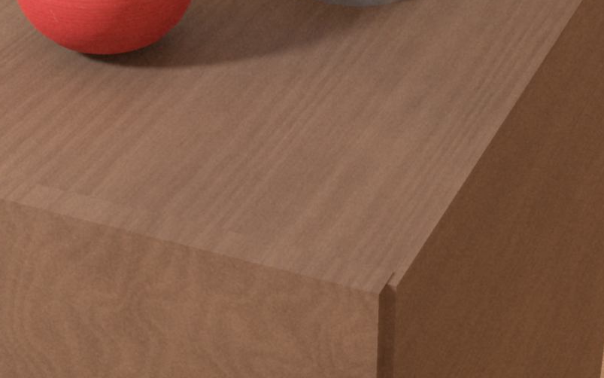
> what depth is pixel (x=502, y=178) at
63.7 cm.
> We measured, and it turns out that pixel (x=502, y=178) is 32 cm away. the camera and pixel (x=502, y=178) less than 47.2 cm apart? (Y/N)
Y.
